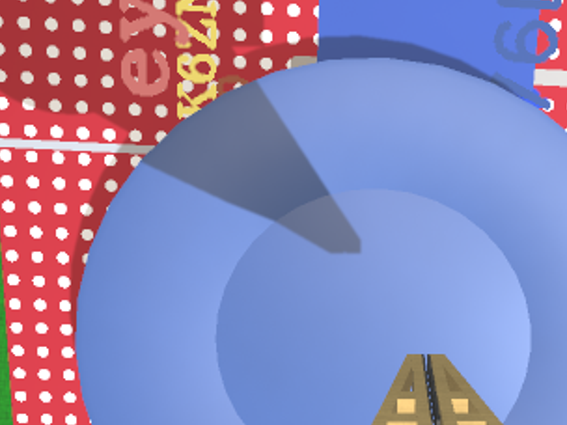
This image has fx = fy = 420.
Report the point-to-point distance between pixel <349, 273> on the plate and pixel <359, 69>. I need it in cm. around 8.4cm
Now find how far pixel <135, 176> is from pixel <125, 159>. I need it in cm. around 2.1cm
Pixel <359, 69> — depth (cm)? around 15.6cm
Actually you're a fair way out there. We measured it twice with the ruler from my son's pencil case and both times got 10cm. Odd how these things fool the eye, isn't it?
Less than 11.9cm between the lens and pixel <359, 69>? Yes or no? yes
